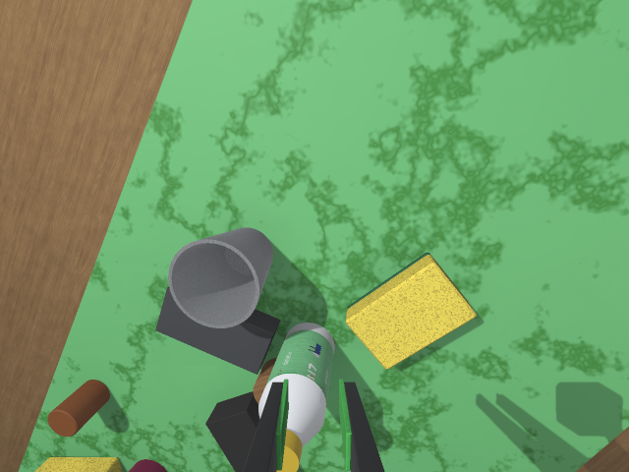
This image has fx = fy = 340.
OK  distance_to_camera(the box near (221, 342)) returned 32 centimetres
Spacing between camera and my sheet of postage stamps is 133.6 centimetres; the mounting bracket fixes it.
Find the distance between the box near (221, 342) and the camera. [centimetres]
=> 32 centimetres
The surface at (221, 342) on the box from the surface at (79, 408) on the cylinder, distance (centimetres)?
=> 18.2 centimetres
